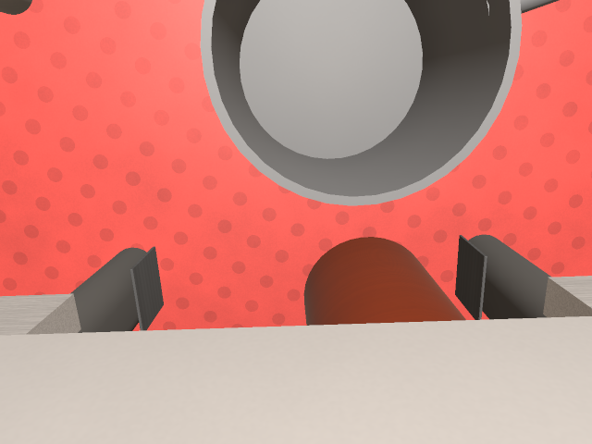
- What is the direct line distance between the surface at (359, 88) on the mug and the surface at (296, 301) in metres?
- 0.117 meters
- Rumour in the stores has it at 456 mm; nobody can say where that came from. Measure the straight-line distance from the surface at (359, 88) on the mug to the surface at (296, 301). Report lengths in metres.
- 0.117 meters
